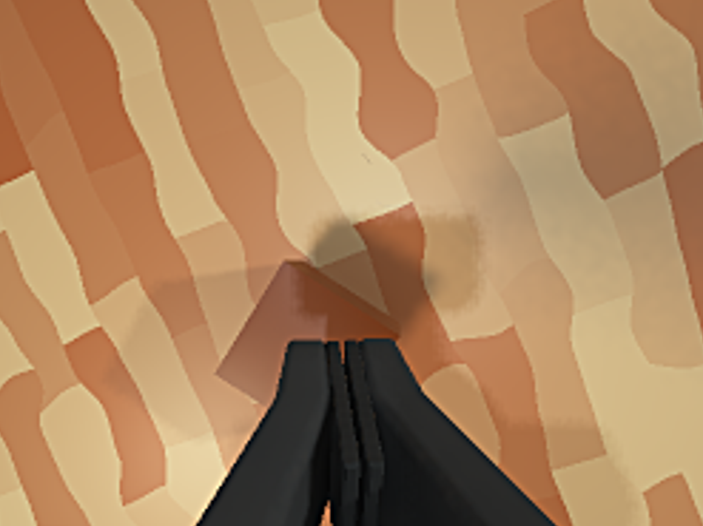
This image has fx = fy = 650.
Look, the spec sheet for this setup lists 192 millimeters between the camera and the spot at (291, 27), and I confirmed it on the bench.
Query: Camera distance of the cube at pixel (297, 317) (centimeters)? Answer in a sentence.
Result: That's 15.8 centimetres.
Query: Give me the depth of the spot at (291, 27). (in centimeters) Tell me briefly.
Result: Using the given value, 19.2 centimetres.
